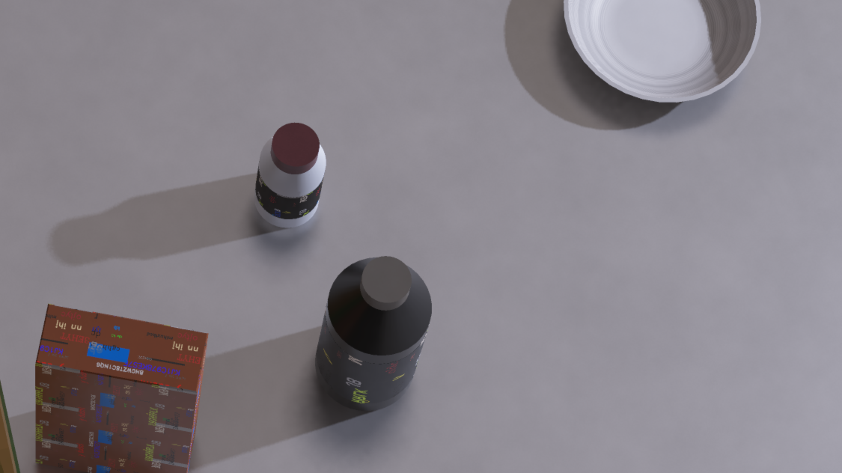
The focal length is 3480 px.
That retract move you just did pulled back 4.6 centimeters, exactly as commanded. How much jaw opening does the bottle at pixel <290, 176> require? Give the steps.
Depth ≈ 220.1 cm
Endpoints: (258, 169), (322, 180)
Size in pixels = √((322 - 258)² + (180 - 169)²) = 65 px
Actual size = depth · size in pixels / focal length = 220.1 · 65 / 3480 = 4.1 cm
